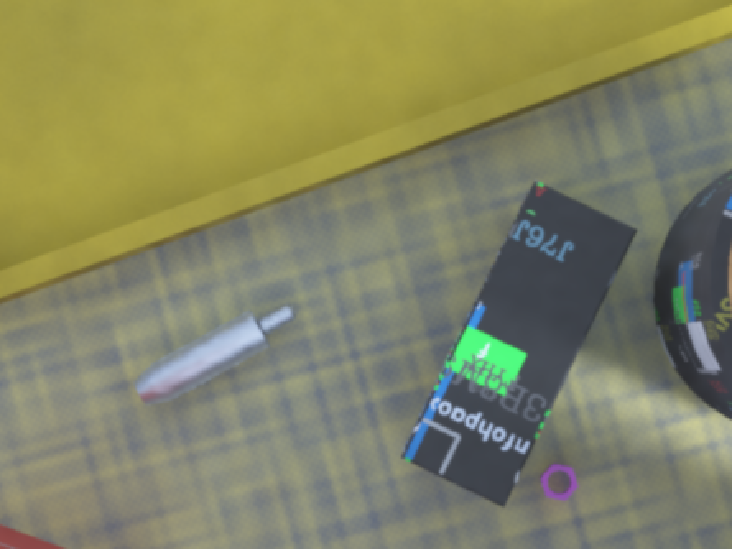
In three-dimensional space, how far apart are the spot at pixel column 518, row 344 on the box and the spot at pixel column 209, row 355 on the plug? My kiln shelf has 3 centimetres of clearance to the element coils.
10.7 centimetres.
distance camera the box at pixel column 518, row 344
53.4 centimetres.
